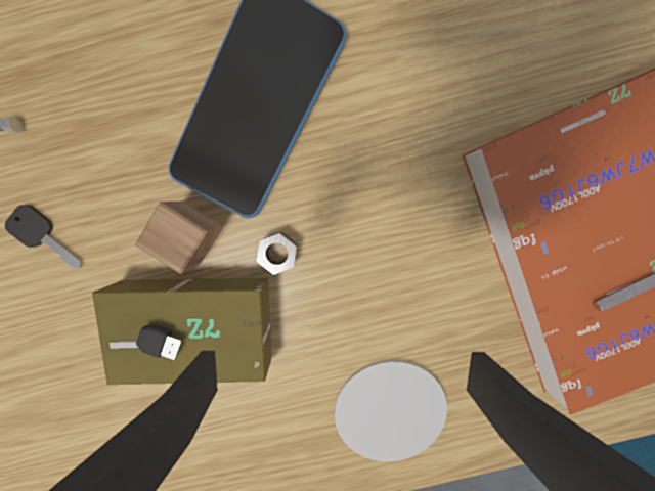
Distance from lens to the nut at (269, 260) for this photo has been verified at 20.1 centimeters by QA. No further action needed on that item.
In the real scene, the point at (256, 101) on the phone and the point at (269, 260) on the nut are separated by 10.7 centimeters, point to point.
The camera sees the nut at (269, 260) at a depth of 20.1 centimeters.
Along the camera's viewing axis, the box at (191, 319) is 18.6 centimeters out.
